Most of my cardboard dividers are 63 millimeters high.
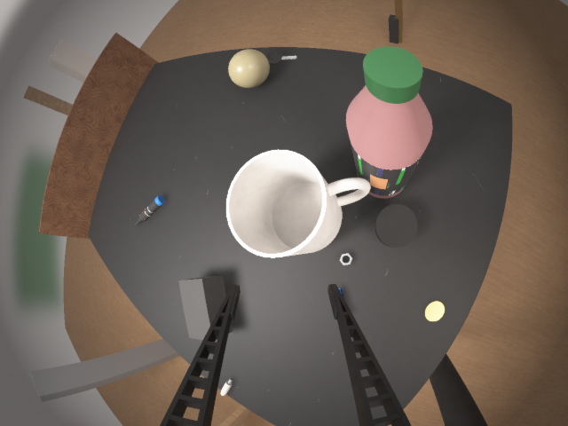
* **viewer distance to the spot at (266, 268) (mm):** 284
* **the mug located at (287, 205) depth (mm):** 280
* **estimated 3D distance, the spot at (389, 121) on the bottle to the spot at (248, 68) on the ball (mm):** 260
